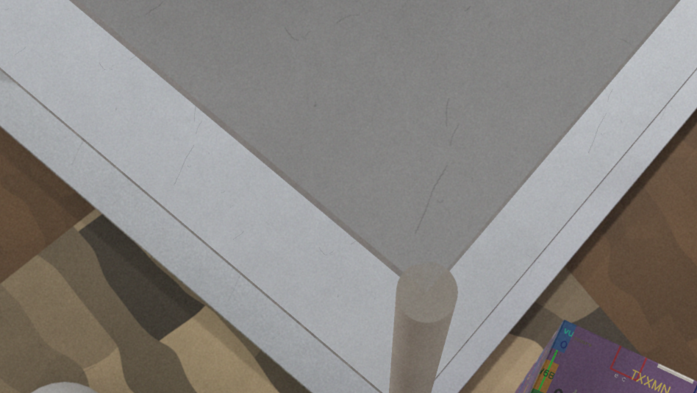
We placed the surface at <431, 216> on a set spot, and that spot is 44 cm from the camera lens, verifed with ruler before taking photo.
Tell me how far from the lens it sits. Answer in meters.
0.44 meters.

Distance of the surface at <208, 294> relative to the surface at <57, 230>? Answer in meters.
0.098 meters.

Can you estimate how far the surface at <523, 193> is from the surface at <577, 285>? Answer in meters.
0.305 meters.

